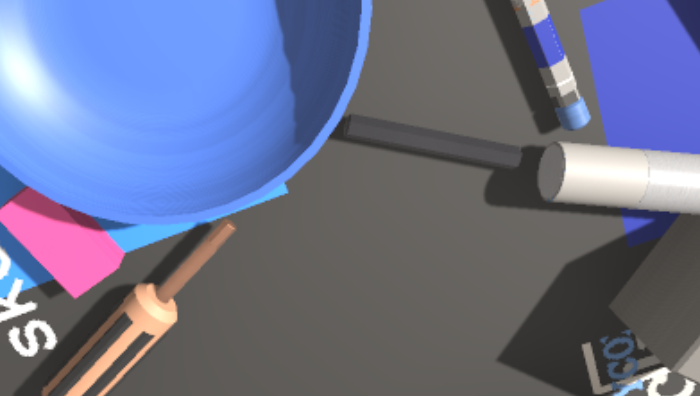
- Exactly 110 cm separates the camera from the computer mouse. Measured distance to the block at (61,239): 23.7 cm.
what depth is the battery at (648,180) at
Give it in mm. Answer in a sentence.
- That's 249 mm.
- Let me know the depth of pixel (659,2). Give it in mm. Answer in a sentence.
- The depth is 249 mm.
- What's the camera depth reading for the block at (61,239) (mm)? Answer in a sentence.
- I'll go with the given 237 mm.
